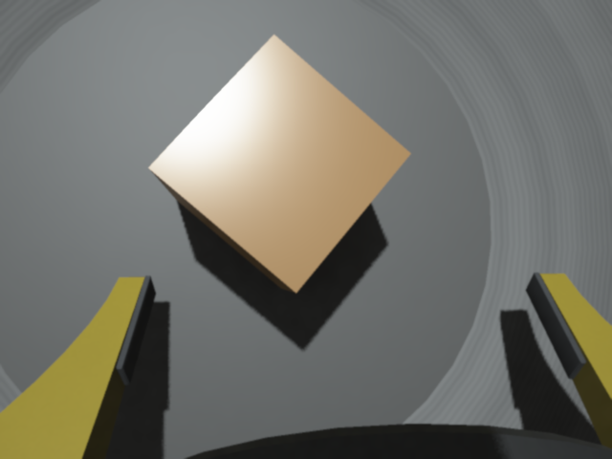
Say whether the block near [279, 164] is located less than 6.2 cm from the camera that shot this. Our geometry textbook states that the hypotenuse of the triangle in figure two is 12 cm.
No

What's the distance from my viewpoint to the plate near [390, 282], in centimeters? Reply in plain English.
About 12.5 cm.

